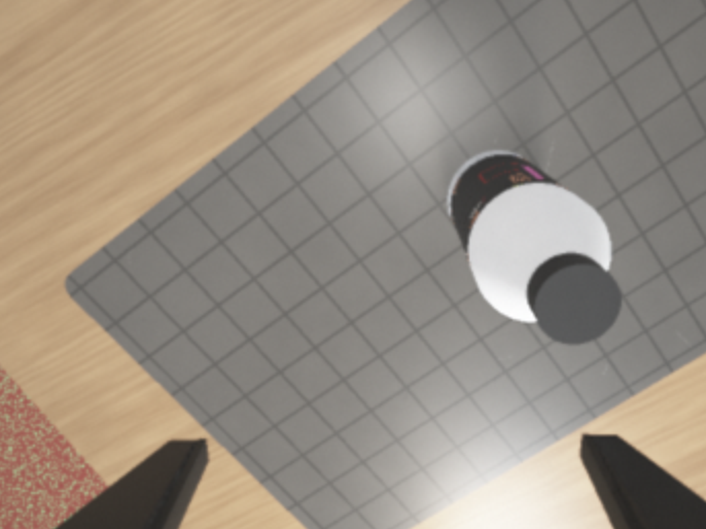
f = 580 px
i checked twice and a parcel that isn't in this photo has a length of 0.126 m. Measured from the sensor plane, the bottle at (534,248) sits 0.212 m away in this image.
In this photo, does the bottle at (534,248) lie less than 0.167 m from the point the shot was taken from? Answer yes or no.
No.
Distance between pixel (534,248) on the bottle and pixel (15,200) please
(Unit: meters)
0.311 m.
